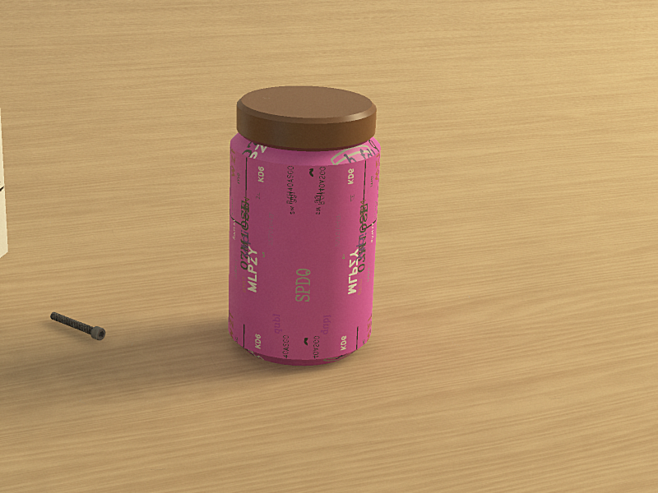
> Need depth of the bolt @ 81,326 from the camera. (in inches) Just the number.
24.4
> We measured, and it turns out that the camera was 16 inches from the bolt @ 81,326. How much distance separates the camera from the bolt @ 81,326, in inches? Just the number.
16
